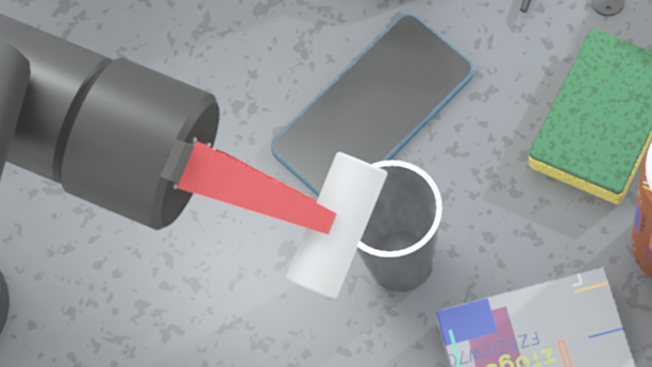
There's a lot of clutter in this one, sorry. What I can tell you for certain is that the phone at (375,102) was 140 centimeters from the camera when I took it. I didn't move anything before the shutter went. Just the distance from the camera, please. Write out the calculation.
Depth ≈ 140.0 cm (your figure)
Answer: 140.0 cm
